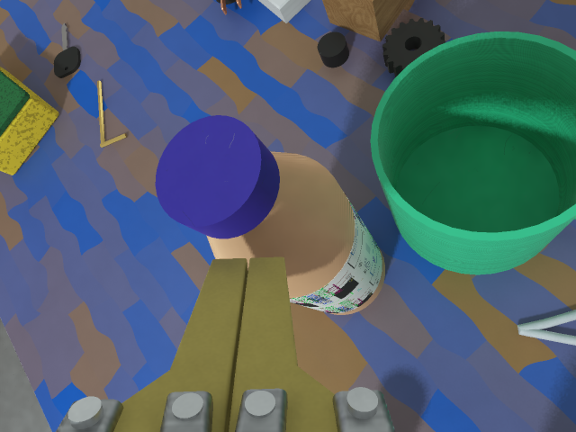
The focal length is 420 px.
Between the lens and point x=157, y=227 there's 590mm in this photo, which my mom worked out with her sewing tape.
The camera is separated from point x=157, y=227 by 590mm.
